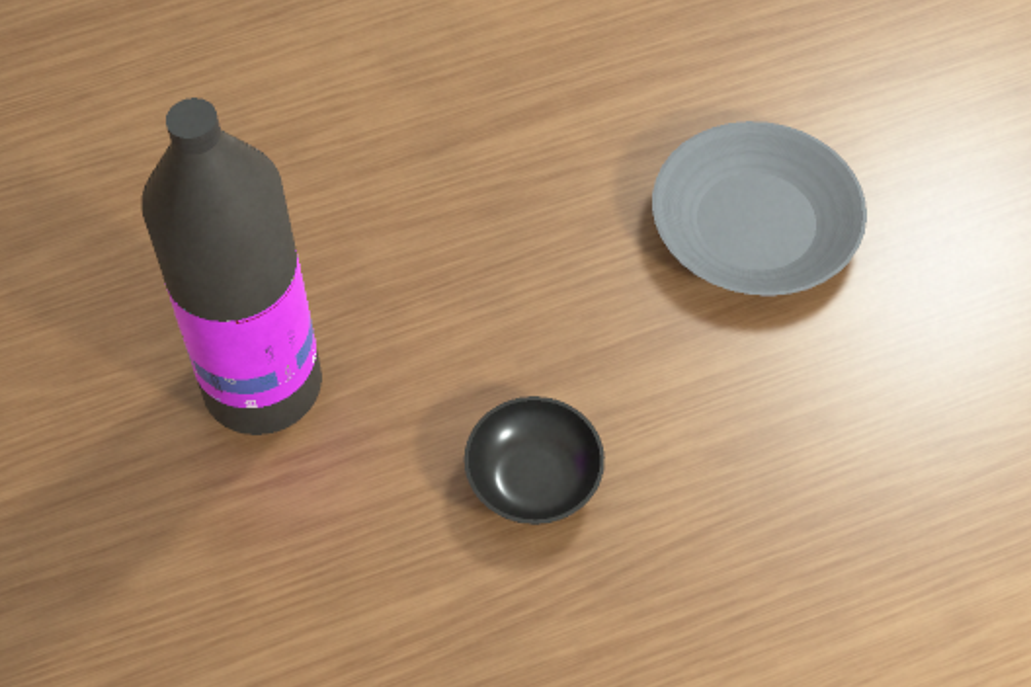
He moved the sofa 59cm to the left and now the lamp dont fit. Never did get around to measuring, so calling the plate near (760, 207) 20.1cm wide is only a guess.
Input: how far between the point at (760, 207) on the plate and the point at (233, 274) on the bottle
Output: 45.3cm
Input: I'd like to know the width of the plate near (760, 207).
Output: 15.9cm
